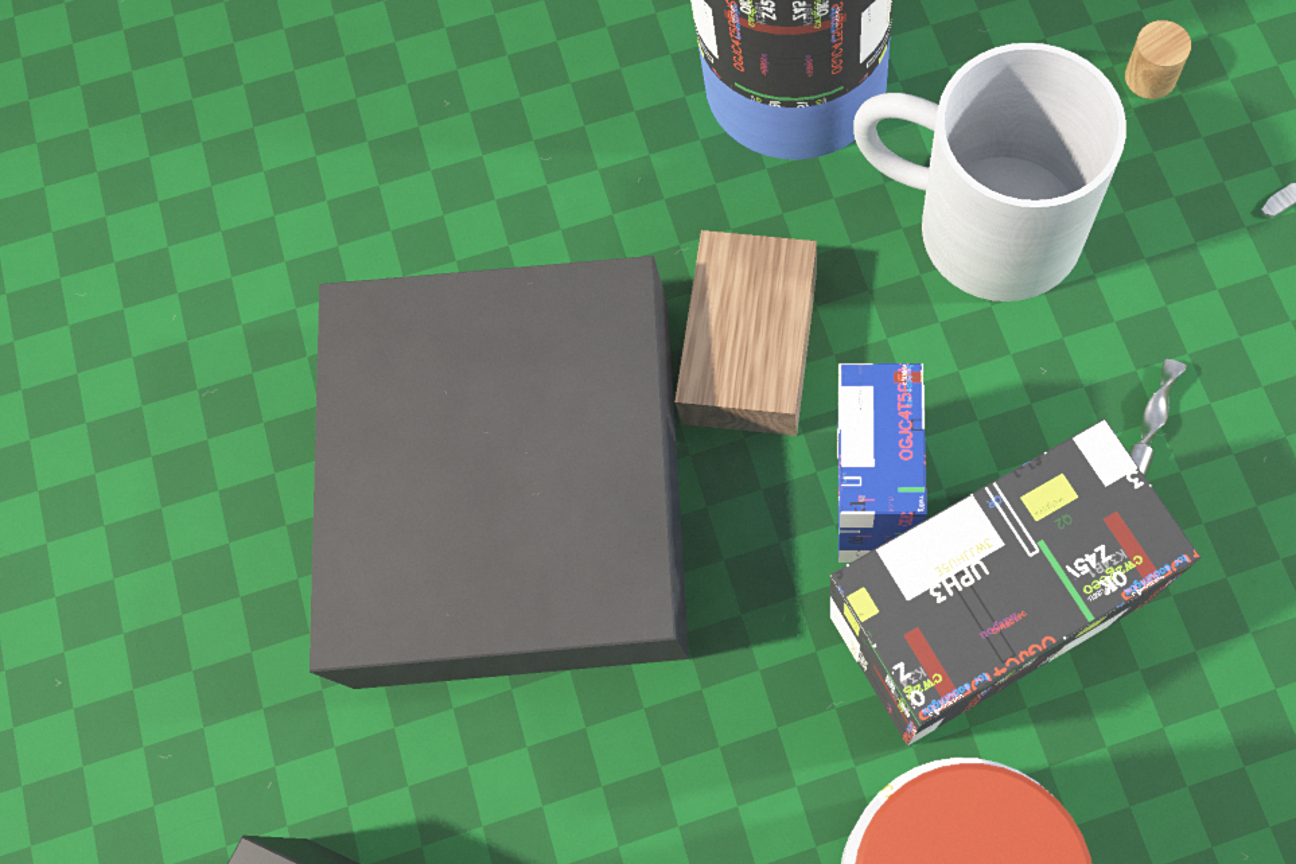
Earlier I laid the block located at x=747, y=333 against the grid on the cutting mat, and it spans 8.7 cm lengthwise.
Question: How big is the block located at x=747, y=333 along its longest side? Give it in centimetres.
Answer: 8.7

